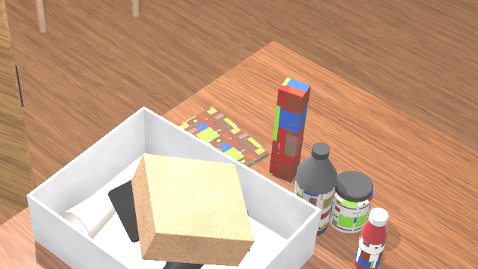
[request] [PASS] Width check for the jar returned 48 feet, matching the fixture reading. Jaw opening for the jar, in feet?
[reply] It looks closer to 0.2 feet, so I'd double-check that 48 feet.
